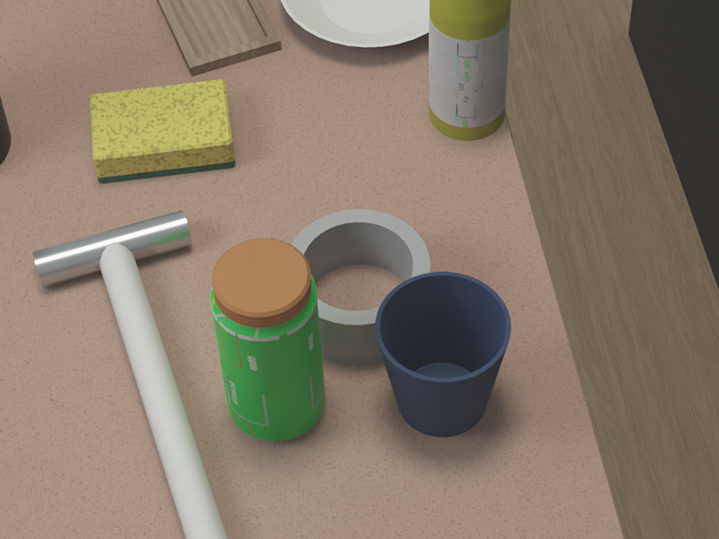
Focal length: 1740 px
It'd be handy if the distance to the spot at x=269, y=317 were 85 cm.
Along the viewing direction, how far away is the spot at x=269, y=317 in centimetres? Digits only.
103.8
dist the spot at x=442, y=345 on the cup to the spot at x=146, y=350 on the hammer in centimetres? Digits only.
19.9
